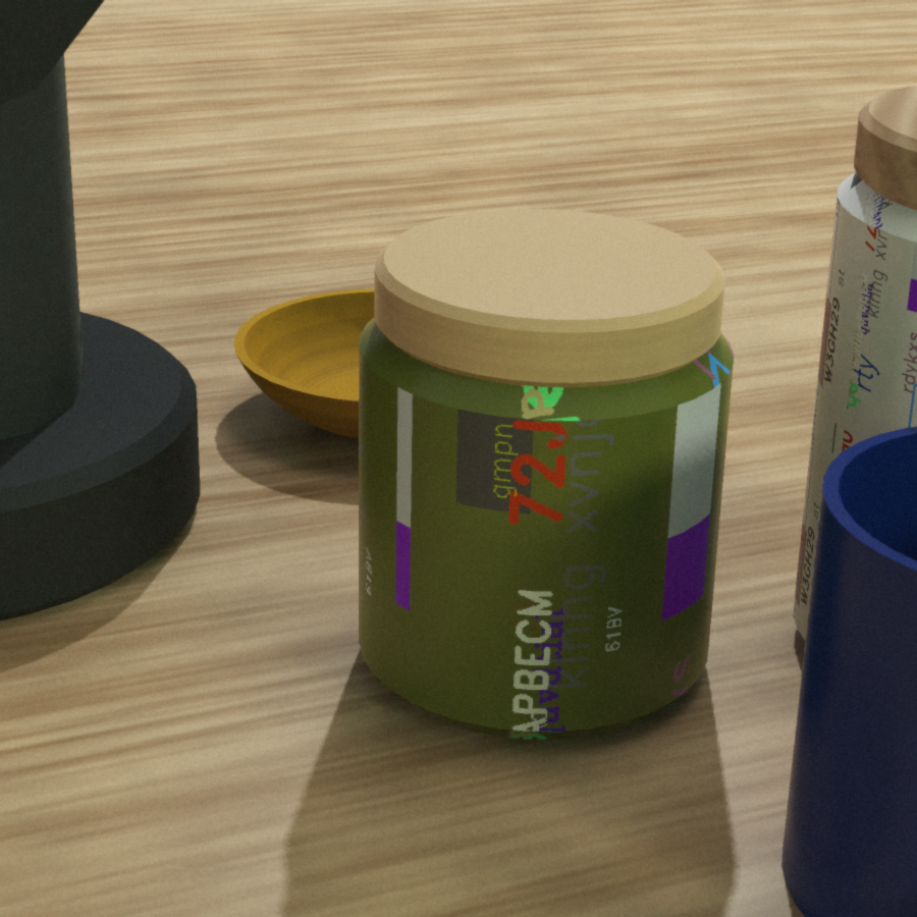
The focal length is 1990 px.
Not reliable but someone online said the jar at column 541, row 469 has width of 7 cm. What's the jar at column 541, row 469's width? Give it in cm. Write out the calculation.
Distance from the camera ≈ 44.2 cm
Opposite edges: (359, 458), (722, 489)
Apparent size = √((722 − 359)² + (489 − 458)²) = 364 px
True size = distance from the camera × apparent size / focal length = 44.2 × 364 / 1990 = 8.1 cm
